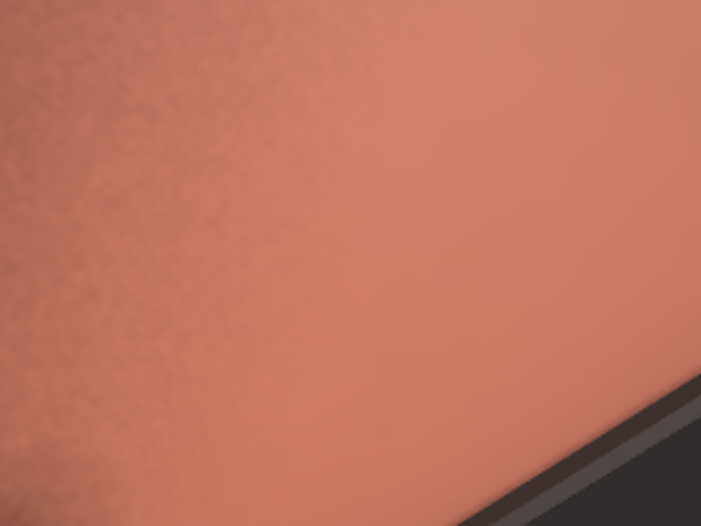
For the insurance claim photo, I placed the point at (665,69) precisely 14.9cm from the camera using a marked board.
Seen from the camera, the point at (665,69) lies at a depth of 14.9cm.
